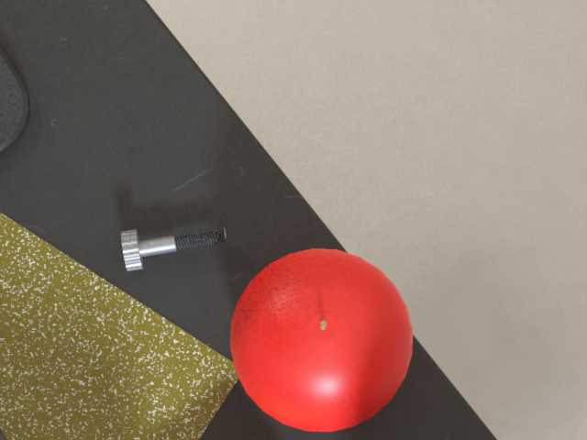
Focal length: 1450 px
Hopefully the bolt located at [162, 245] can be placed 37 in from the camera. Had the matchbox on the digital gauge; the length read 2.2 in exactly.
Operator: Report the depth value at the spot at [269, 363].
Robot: It's 24.5 in away.
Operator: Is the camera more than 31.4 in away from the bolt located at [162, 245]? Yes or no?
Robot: no
